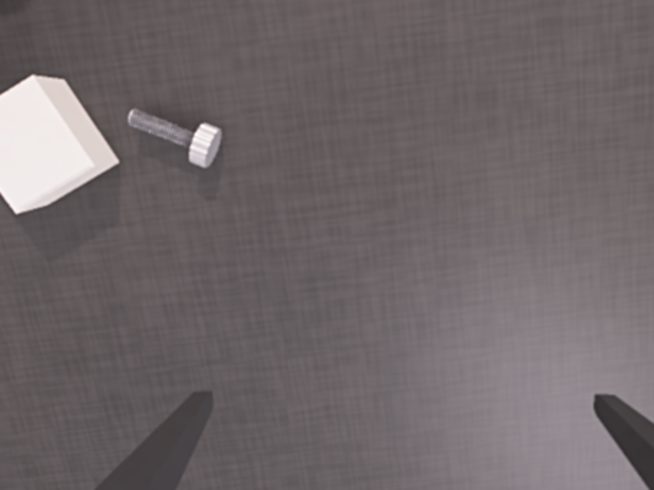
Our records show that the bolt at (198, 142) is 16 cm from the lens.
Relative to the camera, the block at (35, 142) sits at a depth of 15.8 cm.
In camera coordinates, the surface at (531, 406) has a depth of 19.2 cm.
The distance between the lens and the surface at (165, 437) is 10.6 cm.
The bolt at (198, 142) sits 16 cm from the camera.
